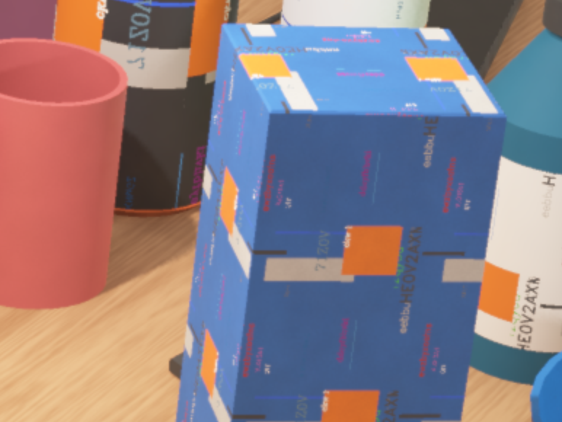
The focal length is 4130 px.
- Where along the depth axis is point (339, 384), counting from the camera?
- Seen from the camera, point (339, 384) lies at a depth of 4.4 ft.
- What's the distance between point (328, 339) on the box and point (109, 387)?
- The distance from point (328, 339) on the box to point (109, 387) is 0.8 ft.
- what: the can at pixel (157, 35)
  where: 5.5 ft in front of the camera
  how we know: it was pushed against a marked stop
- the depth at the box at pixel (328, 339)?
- The depth of the box at pixel (328, 339) is 4.4 ft.
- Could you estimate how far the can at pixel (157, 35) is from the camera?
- The distance between the lens and the can at pixel (157, 35) is 5.5 ft.
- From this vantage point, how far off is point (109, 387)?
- The z-distance from the camera to point (109, 387) is 5.2 ft.
